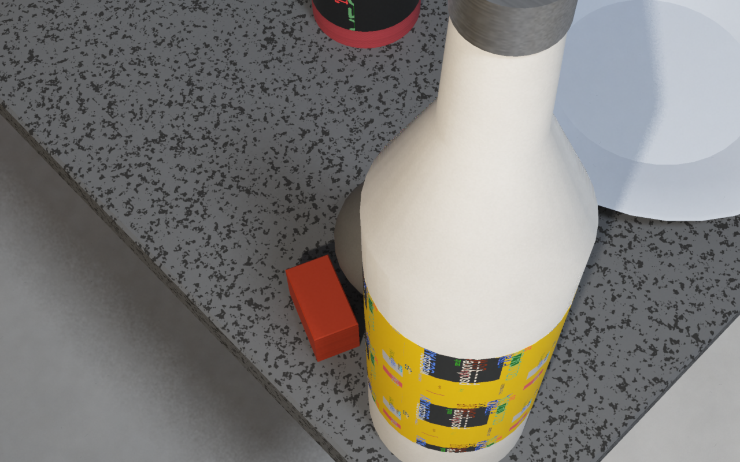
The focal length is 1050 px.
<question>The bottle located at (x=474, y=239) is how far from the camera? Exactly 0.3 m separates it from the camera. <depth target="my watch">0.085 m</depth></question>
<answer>The depth is 0.3 m.</answer>
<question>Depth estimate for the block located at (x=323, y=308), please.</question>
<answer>The camera is 0.492 m from the block located at (x=323, y=308).</answer>
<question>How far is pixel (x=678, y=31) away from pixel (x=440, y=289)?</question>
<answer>It comes to 0.346 m.</answer>
